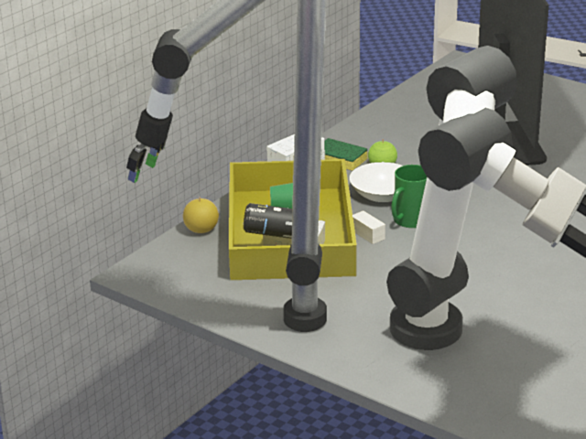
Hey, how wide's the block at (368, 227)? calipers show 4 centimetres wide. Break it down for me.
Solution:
True size ~ 4.0 cm (from the question)
Answer: 4.0 cm
